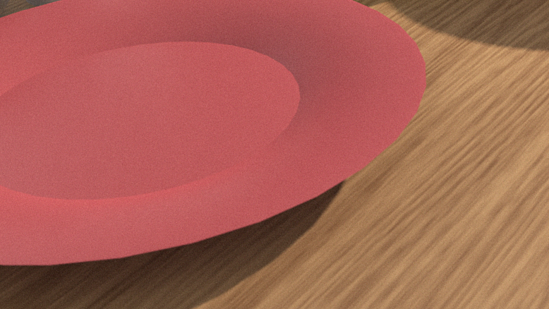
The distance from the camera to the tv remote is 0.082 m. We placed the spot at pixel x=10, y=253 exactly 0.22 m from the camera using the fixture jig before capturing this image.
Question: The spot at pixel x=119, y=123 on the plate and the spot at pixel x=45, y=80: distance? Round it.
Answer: approx. 0.06 m

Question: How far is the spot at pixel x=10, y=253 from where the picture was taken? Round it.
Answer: 0.22 m

